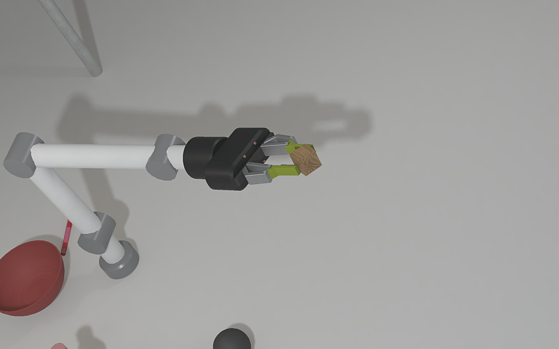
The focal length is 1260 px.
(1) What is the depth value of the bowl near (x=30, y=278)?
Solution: ~253 cm
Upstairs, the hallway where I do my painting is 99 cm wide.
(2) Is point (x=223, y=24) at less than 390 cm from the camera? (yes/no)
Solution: Yes
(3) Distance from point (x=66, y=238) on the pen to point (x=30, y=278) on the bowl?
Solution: ~11 cm
